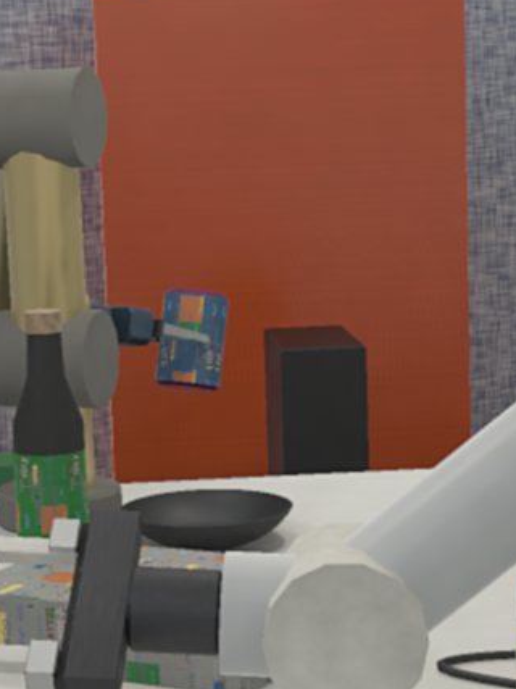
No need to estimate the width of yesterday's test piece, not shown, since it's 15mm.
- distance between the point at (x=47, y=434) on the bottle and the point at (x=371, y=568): 574mm
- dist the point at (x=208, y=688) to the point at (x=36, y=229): 596mm
